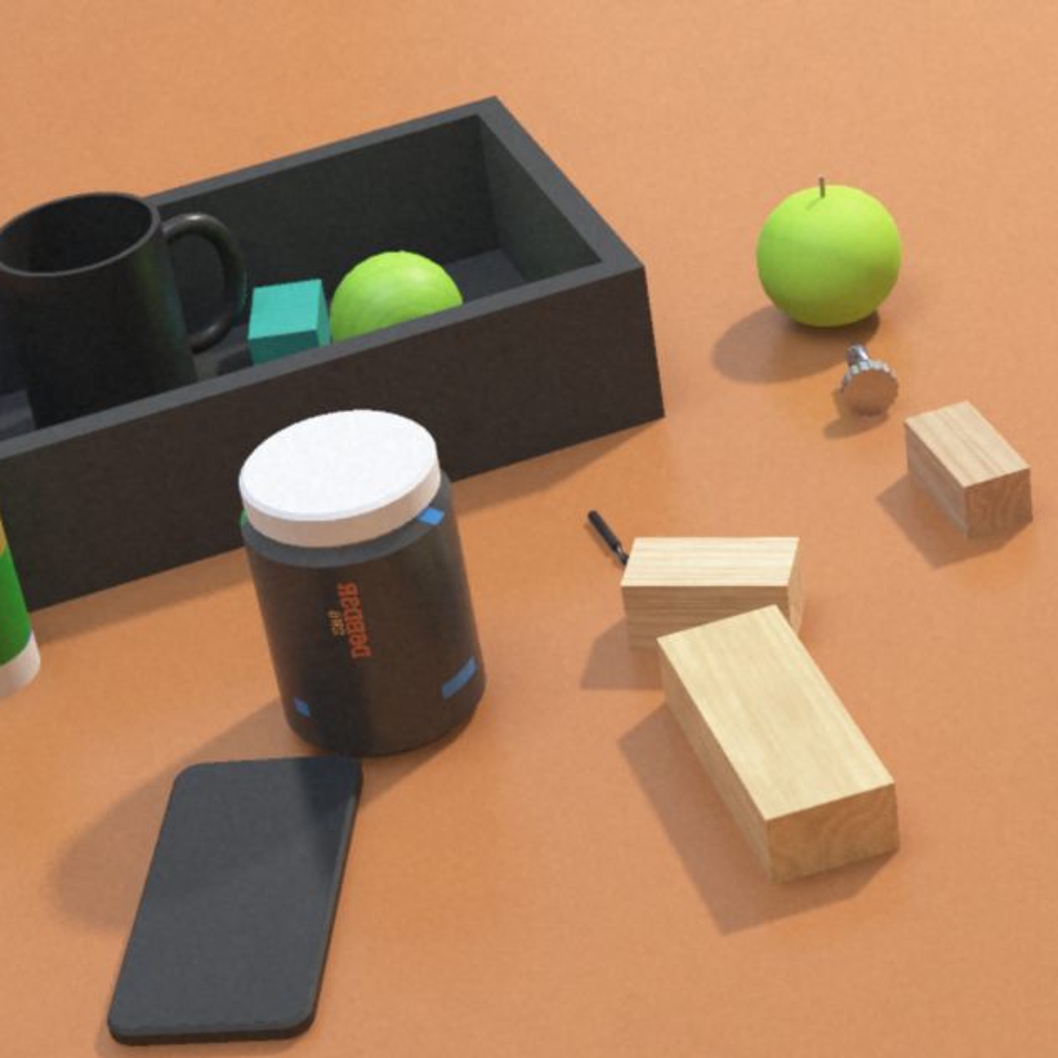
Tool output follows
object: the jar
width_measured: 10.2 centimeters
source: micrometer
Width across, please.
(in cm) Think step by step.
True size = 10.2 cm (your figure)
So the width is 10.2 cm.
